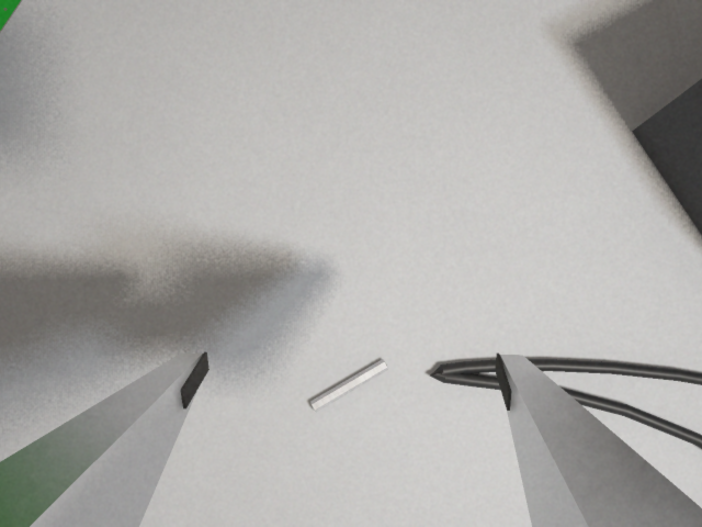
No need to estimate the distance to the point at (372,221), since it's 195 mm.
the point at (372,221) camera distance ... 195 mm
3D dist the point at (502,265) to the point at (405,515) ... 86 mm
